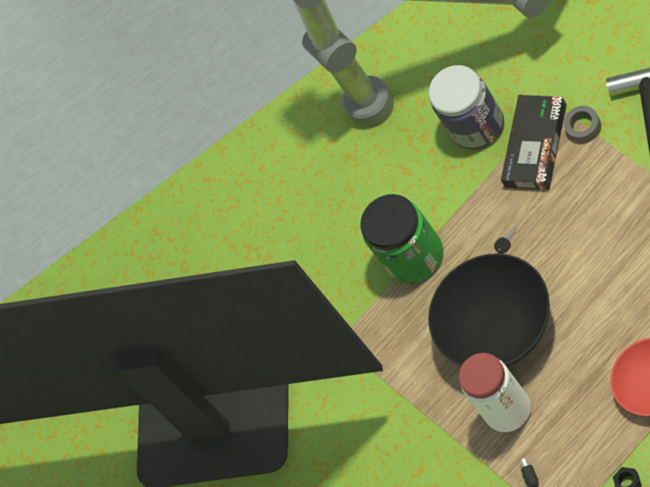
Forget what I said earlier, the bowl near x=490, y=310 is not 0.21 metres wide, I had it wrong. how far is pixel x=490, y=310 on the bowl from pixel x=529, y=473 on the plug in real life 0.26 metres
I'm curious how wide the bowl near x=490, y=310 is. 0.16 metres
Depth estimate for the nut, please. 4.06 metres
